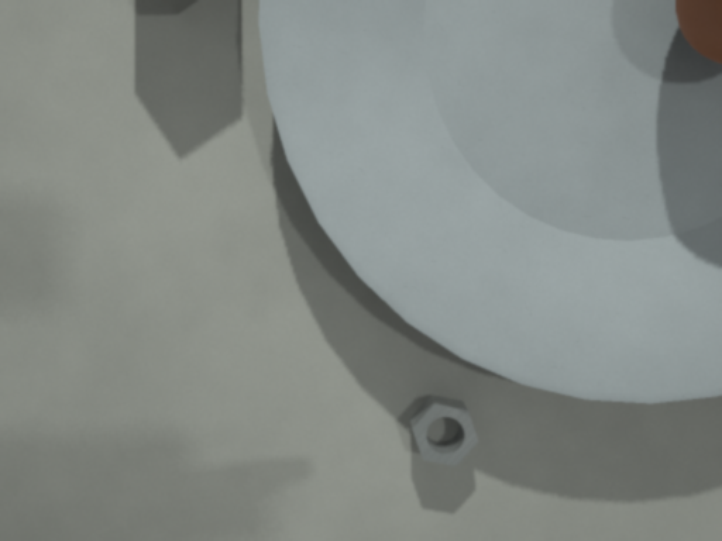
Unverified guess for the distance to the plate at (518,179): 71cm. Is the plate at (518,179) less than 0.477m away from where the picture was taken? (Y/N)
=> Y
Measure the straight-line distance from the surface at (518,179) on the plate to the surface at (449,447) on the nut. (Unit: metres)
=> 0.092
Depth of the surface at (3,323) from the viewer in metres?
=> 0.196
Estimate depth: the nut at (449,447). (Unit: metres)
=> 0.194
